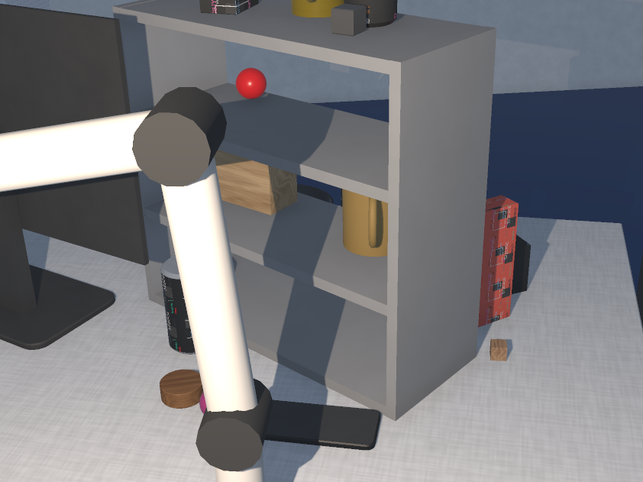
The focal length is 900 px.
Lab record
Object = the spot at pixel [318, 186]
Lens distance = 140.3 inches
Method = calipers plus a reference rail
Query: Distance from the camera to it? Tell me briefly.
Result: 140.3 inches from the camera.
